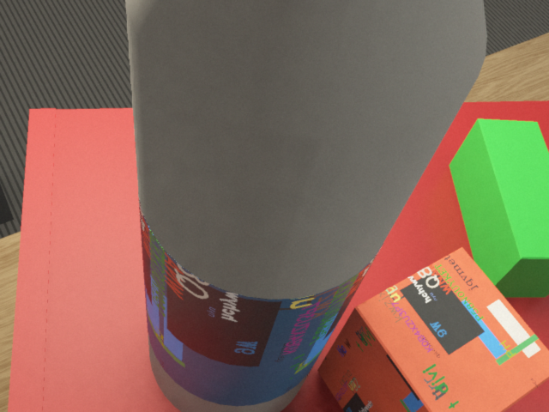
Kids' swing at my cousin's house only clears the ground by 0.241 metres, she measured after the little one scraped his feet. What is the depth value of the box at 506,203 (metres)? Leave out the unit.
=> 0.361
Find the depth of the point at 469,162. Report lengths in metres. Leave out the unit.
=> 0.406
